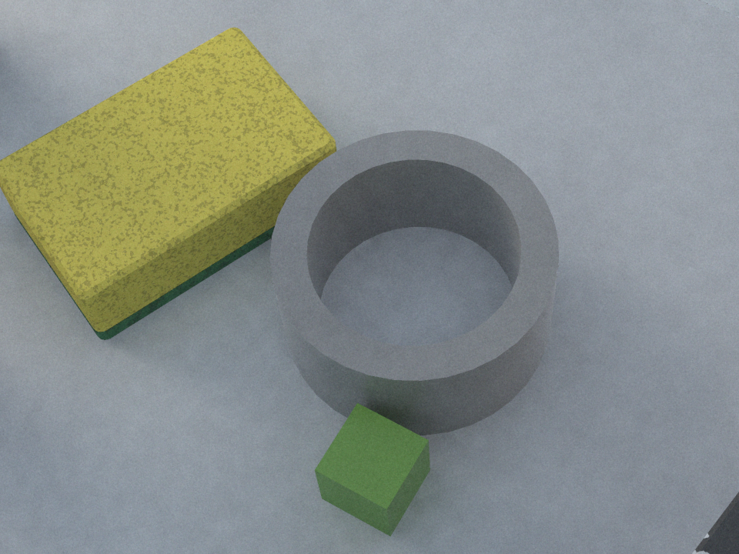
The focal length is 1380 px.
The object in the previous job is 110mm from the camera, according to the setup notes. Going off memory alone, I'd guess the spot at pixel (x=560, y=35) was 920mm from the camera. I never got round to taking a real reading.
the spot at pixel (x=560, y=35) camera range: 591mm
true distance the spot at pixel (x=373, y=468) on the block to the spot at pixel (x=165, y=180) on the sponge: 139mm
